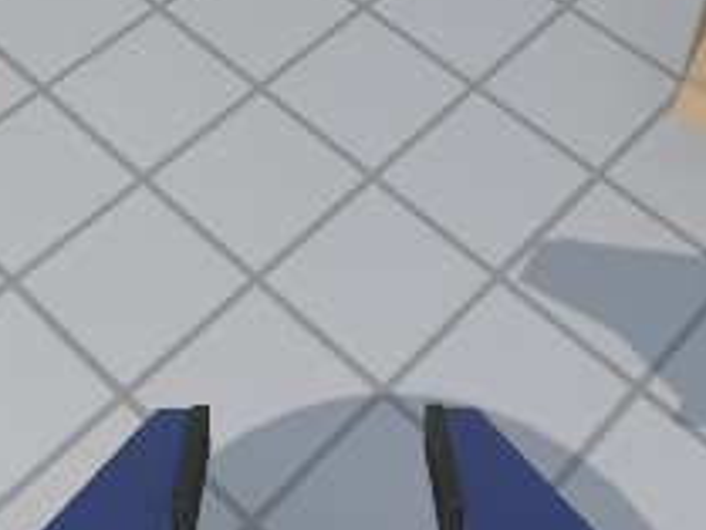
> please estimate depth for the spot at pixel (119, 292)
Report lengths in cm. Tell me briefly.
I'd estimate 21.8cm.
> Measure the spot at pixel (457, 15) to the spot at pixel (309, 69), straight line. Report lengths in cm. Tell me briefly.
About 3.9cm, straight-line.
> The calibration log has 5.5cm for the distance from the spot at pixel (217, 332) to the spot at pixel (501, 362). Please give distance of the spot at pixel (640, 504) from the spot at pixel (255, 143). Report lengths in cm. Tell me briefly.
10.6cm
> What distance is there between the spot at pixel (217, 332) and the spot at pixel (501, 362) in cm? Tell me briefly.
It comes to 5.5cm.
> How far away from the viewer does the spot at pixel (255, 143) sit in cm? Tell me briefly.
That's 23.9cm.
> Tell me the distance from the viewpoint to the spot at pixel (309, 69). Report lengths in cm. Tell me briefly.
24.9cm.
